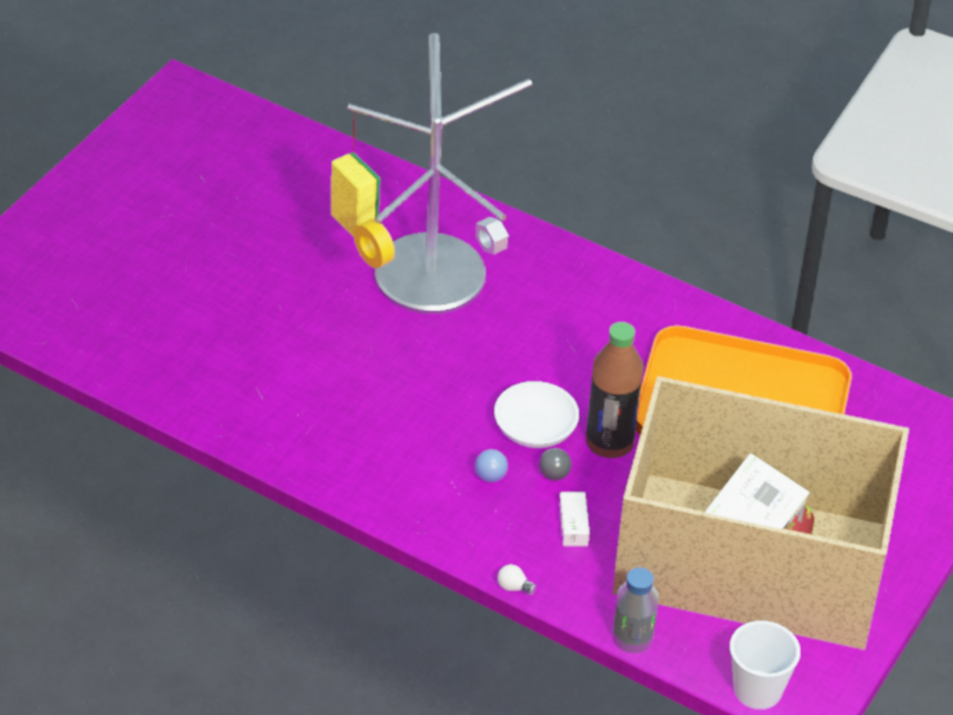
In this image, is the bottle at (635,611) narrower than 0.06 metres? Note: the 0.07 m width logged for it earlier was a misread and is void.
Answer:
Yes
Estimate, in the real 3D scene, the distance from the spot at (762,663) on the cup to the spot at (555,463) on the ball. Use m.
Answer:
0.36 metres
